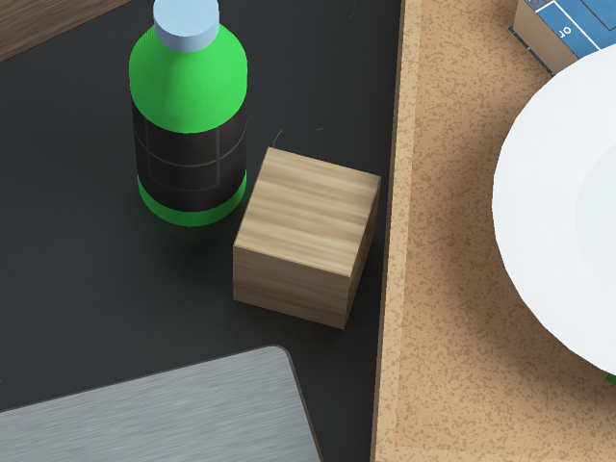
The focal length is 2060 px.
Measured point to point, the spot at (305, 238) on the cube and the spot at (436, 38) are 18.1 cm apart.
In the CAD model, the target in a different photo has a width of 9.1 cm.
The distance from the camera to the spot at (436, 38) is 112.5 cm.
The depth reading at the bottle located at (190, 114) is 97.2 cm.
